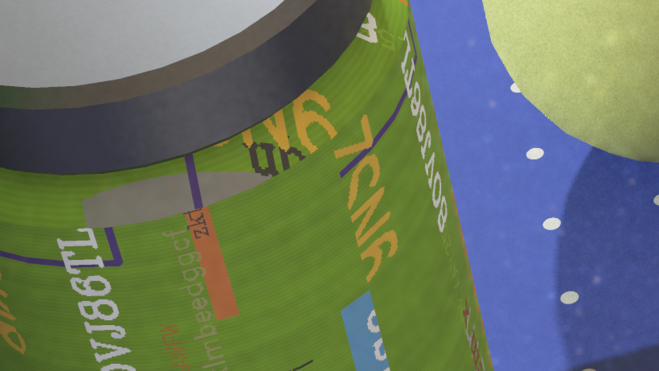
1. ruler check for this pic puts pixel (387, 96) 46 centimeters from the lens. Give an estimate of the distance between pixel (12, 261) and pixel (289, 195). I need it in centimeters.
It comes to 3.8 centimeters.
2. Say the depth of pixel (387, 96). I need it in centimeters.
According to the information above, 46 centimeters.
